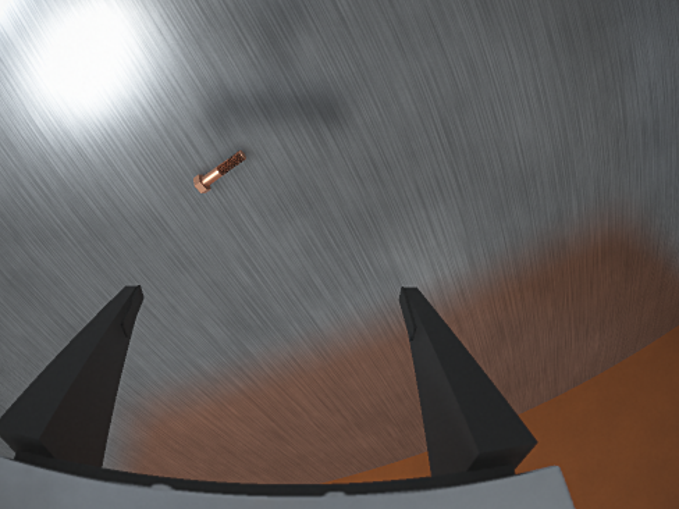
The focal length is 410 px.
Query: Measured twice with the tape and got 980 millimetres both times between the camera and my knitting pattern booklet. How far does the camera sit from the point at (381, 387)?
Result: The camera is 328 millimetres from the point at (381, 387).
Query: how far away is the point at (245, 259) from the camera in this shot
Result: Close to 241 millimetres.
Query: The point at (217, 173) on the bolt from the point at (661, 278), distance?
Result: Approximately 391 millimetres.
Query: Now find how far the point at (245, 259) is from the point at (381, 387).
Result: Roughly 166 millimetres in a straight line.
